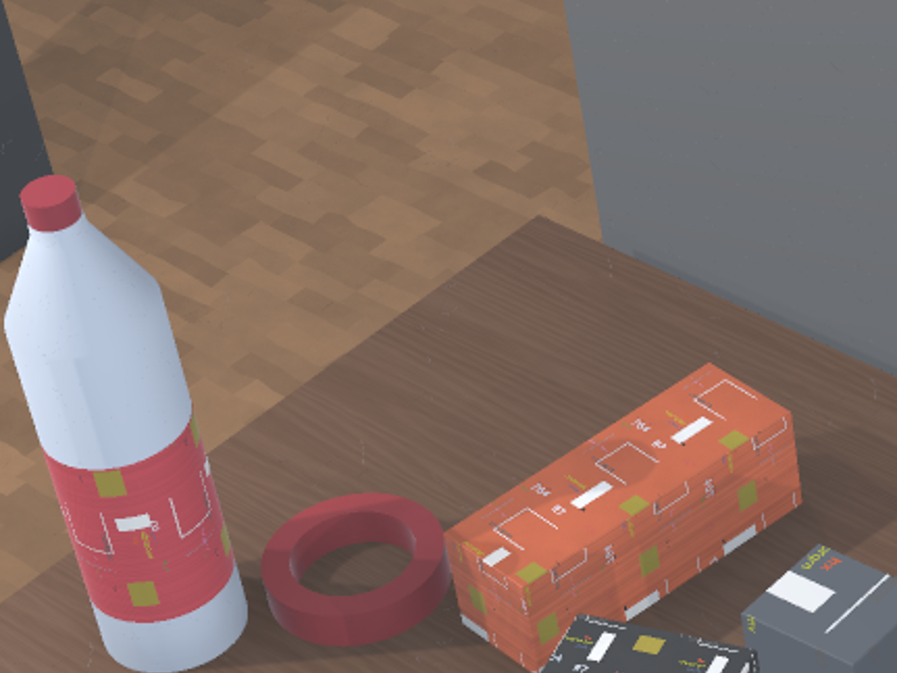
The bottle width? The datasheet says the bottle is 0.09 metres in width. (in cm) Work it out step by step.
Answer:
Actual size ≈ 9.0 cm (given)
No estimate is needed, so the answer is 9.0 cm.
